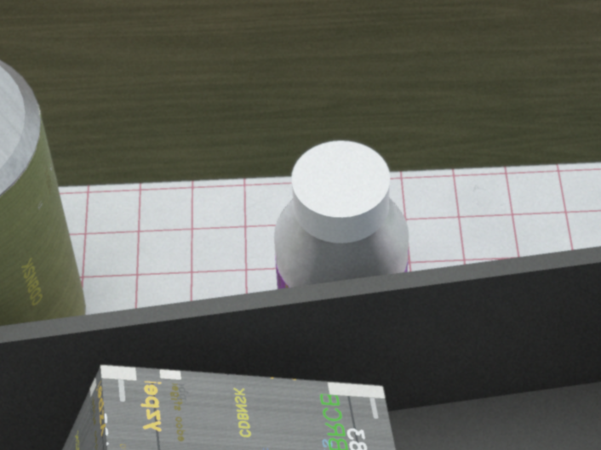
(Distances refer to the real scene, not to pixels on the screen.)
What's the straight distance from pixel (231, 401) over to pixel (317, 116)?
26.1 inches

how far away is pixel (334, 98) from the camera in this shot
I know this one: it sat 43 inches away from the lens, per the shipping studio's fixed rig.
43 inches

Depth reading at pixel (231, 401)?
17.6 inches

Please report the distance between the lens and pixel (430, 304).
19.1 inches

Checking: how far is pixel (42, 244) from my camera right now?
19.6 inches

